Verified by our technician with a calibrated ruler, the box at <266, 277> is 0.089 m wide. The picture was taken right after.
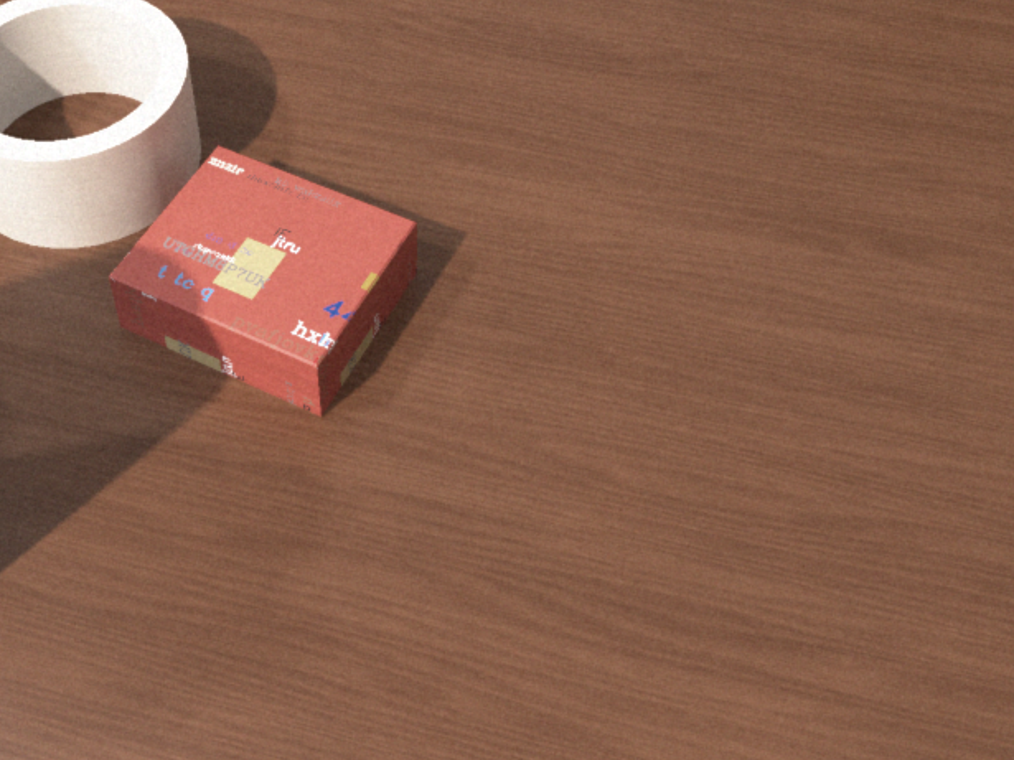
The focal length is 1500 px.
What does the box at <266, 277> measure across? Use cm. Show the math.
True size ≈ 8.9 cm (given)
There's nothing to calculate: the width is 8.9 cm.
